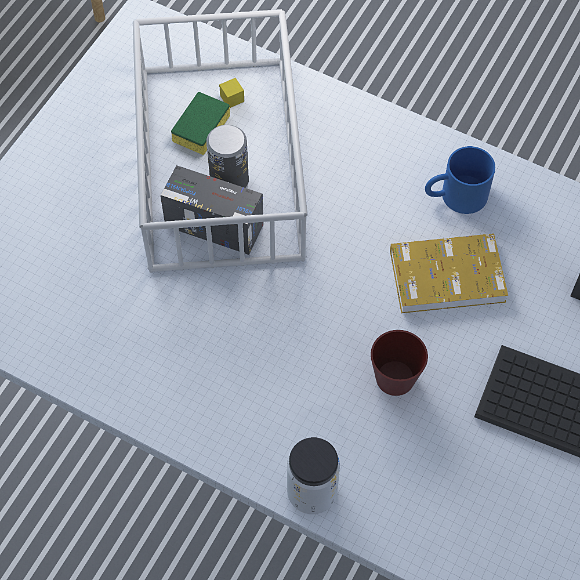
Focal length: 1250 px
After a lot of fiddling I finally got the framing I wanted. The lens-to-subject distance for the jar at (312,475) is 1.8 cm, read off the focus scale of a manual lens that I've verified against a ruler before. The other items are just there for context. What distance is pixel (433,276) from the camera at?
2.02 metres.
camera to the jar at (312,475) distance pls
It looks closer to 1.75 metres, so I'd double-check that 1.8 cm.
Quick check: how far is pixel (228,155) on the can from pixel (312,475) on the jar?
0.57 metres.
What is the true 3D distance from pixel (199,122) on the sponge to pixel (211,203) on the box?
0.22 metres.
